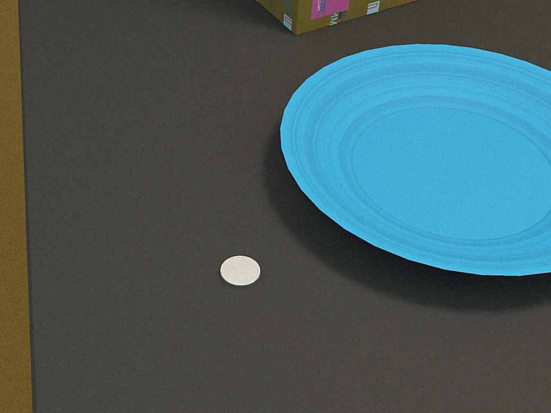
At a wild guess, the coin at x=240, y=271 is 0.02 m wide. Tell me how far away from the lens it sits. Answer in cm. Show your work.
True size ≈ 1.9 cm
Edges: (220, 271), (260, 271)
Apparent size = 260 - 220 = 40 px
Focal length ≈ 810 px
Depth = focal length * true size / apparent size = 810 * 1.9 / 40 = 38.5 cm
